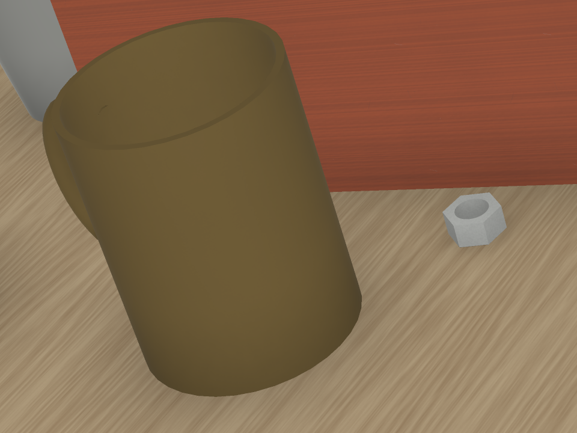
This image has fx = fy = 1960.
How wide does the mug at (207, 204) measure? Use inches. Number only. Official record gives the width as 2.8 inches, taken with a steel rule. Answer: 2.8
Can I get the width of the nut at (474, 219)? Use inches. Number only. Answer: 0.7
